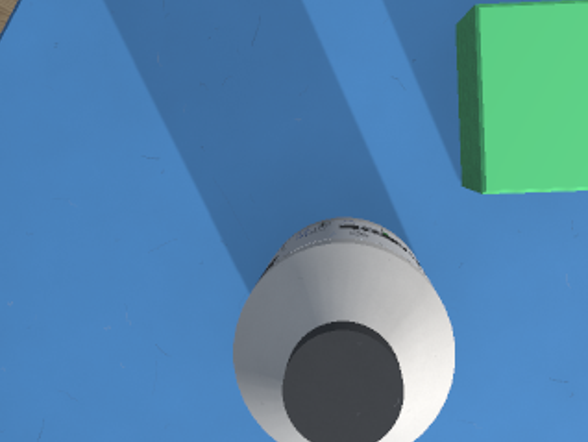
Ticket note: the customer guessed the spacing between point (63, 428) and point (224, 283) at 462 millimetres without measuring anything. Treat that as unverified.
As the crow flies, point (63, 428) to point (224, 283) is 85 millimetres.
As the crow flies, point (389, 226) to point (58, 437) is 154 millimetres.
